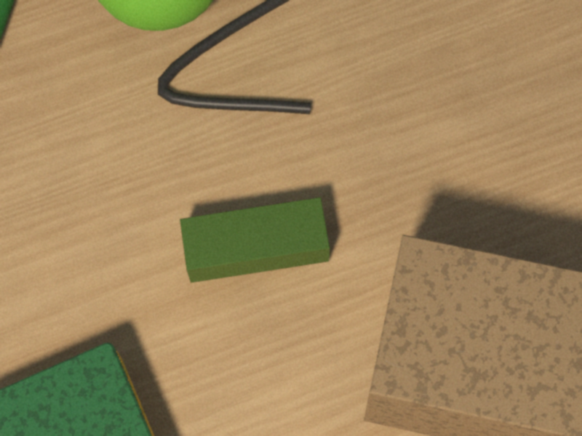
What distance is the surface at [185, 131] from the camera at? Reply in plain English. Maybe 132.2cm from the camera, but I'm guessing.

The depth is 62cm.

